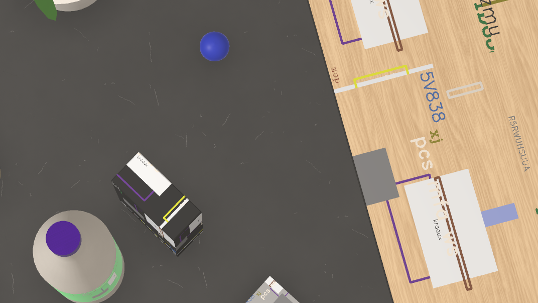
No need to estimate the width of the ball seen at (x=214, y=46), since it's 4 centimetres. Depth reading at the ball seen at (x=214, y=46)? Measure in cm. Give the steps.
Real size = 4.0 cm (your figure)
Edge pixels: (199, 46), (229, 46)
Size in pixels = 229 - 199 = 30 px
Focal length ≈ 1810 px
Distance = focal length · real size / size in pixels = 1810 · 4.0 / 30 = 241.3 cm
